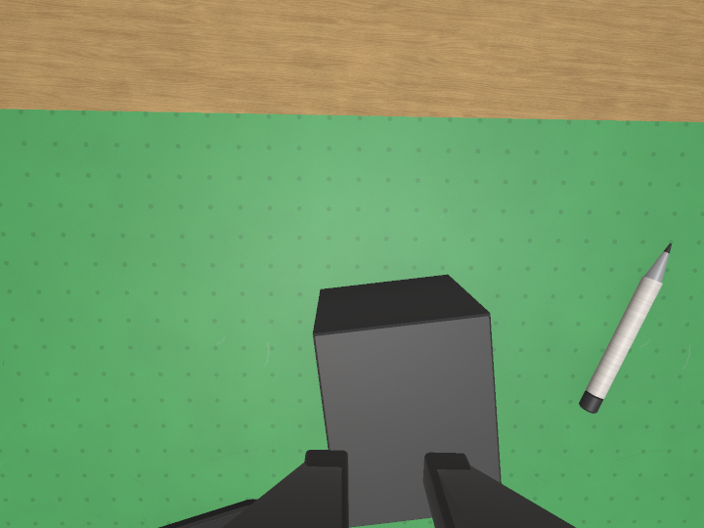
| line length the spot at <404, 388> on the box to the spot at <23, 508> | 9 in. |
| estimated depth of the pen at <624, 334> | 9.6 in. |
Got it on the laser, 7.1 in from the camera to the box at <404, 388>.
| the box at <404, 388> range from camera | 7.1 in. |
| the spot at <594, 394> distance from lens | 9.9 in. |
